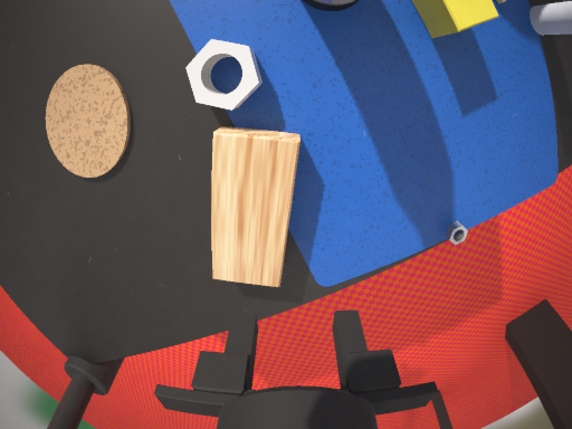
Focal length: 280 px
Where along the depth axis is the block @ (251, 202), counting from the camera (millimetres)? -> 172 millimeters
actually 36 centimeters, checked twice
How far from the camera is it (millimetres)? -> 360 millimeters
